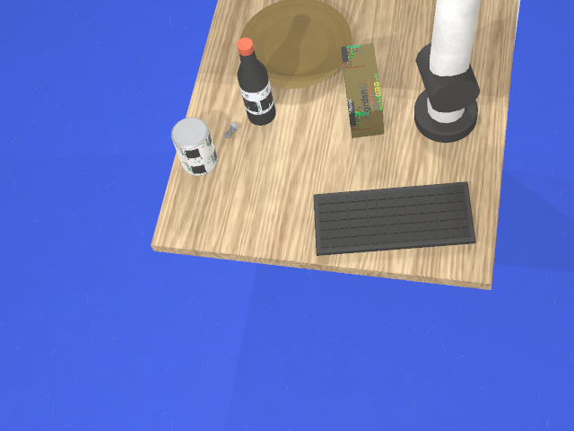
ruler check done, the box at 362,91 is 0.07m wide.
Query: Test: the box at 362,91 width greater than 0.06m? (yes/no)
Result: Yes
